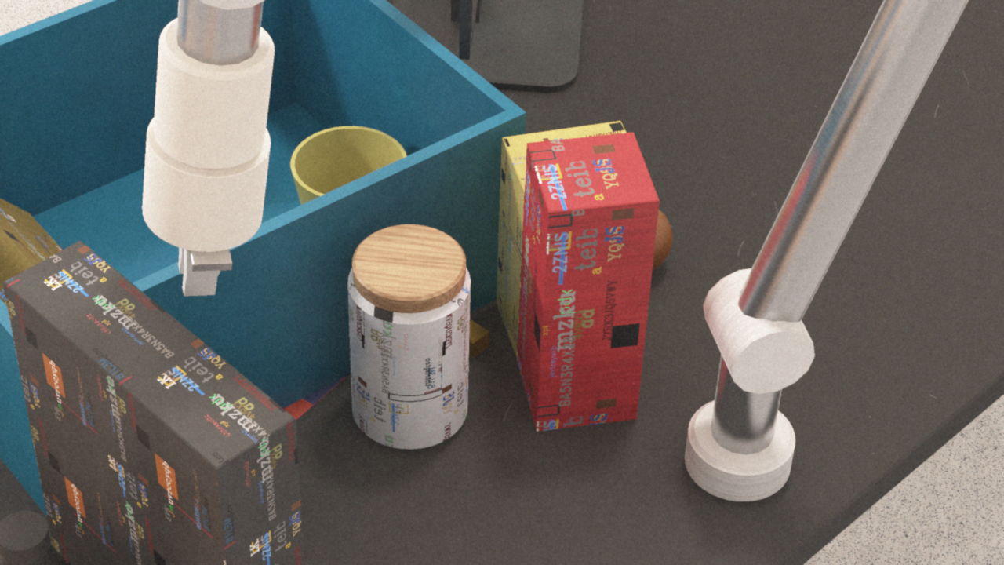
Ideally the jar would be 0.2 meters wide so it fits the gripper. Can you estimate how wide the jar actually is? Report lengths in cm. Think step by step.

Distance: about 137.7 cm
Edge pixels: (350, 336), (468, 336)
Size in pixels = 468 - 350 = 118 px
Focal length: about 2030 px
True size = distance * size in pixels / focal length = 137.7 * 118 / 2030 = 8.0 cm
